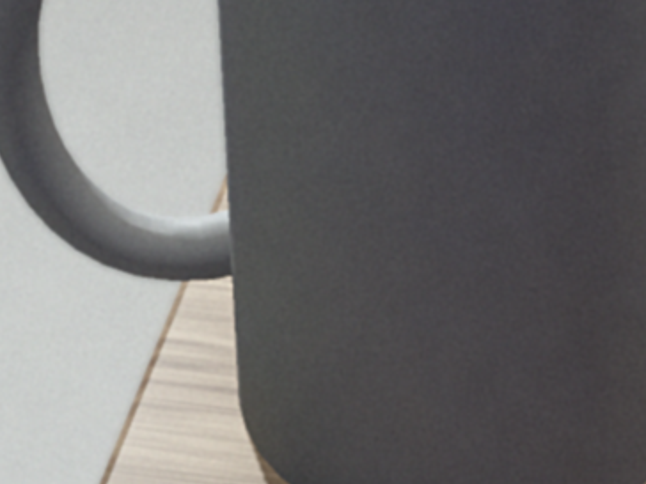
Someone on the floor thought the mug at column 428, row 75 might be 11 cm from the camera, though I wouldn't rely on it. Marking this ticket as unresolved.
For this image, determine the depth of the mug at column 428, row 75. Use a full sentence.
The mug at column 428, row 75 has a depth from the camera of 41.1 cm.
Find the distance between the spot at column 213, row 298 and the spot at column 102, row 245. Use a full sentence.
The direct distance between the spot at column 213, row 298 and the spot at column 102, row 245 works out to 4.1 cm.
